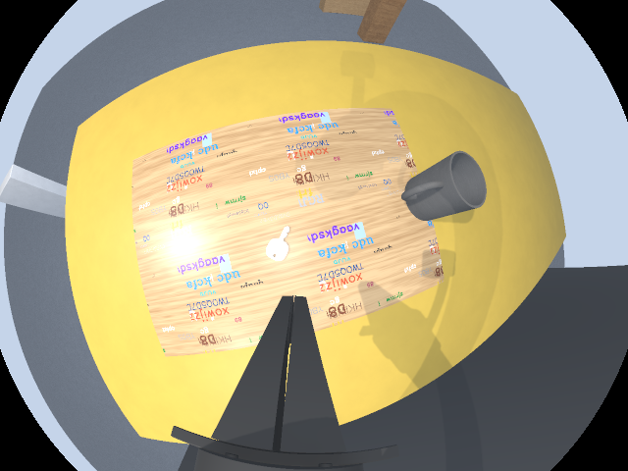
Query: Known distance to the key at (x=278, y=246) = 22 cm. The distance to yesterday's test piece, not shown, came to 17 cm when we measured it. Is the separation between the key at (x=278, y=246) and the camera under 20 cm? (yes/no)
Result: No
